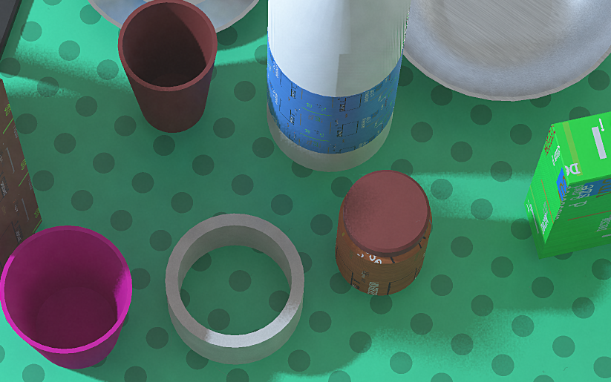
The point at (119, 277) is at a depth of 1.63 m.
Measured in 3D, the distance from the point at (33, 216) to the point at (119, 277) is 0.09 m.
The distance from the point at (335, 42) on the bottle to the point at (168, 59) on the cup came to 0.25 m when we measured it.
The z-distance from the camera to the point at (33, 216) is 1.69 m.
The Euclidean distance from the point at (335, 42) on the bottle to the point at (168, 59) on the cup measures 0.25 m.
